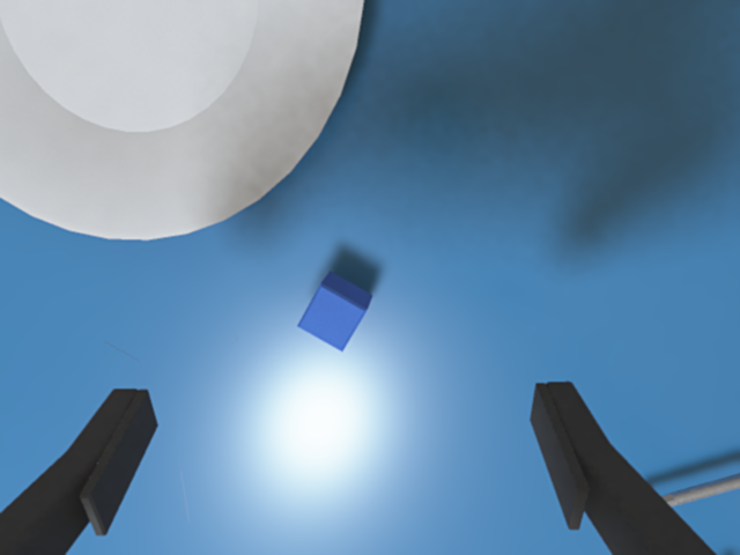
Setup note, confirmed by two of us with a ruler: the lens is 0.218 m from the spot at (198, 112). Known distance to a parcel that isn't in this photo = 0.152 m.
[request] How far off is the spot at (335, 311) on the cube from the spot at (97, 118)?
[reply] 0.126 m
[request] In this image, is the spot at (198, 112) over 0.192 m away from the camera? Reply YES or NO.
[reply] YES
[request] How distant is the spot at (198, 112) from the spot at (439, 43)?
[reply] 0.099 m
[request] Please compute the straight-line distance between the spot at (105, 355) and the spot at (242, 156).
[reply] 0.122 m
